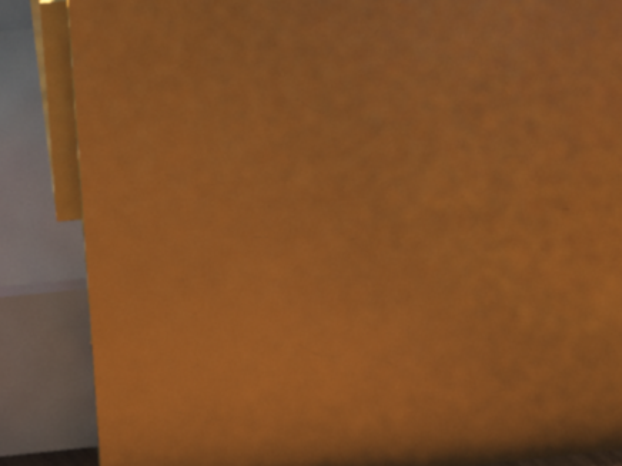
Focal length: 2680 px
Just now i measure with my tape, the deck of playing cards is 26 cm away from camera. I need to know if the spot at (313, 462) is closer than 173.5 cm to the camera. Yep
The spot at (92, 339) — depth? Looks like 125.3 cm.
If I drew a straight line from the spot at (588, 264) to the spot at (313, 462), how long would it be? The distance is about 17.1 cm.
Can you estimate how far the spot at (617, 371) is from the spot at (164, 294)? Estimated: 23.3 cm.
